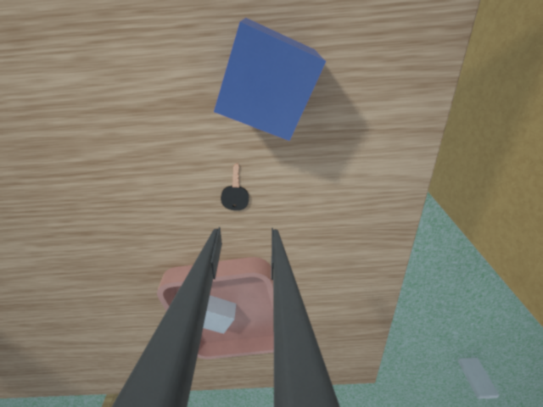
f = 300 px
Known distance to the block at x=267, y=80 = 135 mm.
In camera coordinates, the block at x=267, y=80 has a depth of 135 mm.
